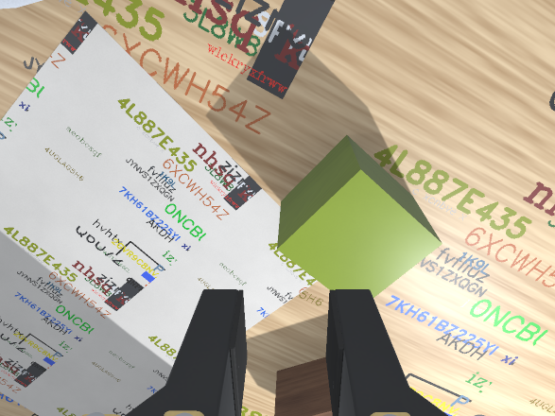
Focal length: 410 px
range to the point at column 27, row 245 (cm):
27.8
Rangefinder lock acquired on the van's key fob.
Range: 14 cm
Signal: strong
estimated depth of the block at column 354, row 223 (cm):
19.6
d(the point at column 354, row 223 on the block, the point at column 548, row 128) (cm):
13.1
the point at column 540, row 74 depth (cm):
21.7
